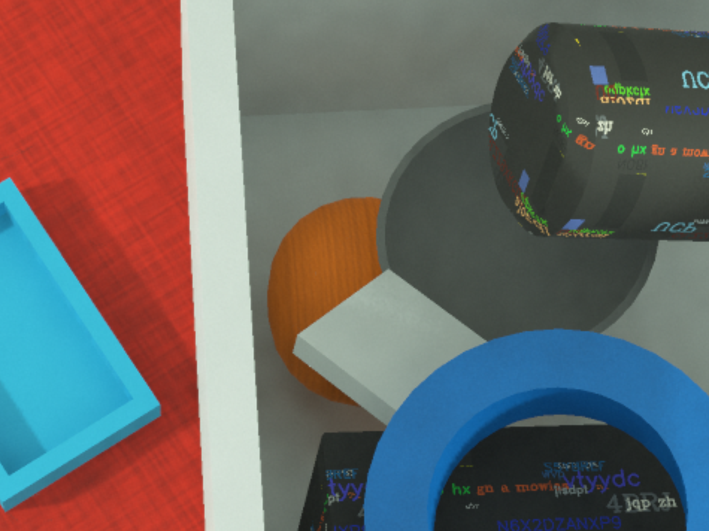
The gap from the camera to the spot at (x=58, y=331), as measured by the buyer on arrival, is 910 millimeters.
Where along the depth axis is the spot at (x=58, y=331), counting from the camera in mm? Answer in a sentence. It's 910 millimeters, as stated.
